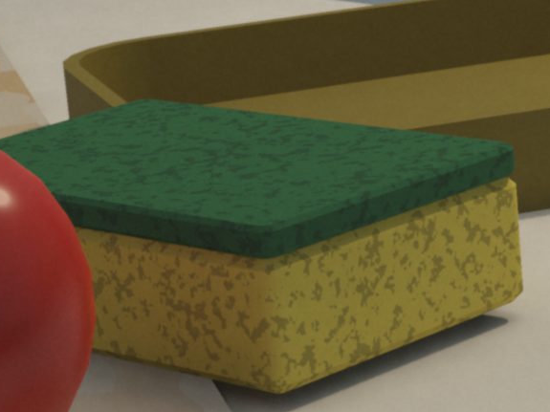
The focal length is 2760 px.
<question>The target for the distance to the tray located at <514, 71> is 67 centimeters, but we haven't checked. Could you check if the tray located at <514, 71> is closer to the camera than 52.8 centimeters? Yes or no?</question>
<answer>No</answer>
